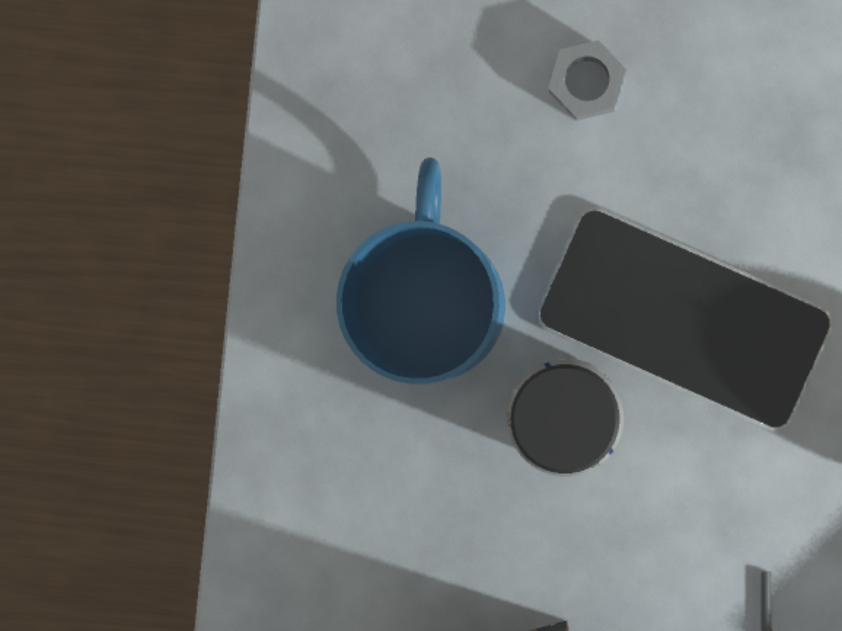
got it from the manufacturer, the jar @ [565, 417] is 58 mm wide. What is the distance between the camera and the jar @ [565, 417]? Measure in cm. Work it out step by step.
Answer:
True span = 5.8 cm, as given
Endpoints: (507, 417), (622, 417)
Span in the image = 622 − 507 = 115 px
Focal length ≈ 2180 px
Depth = focal length × true span / span in the image = 2180 × 5.8 / 115 = 109.9 cm
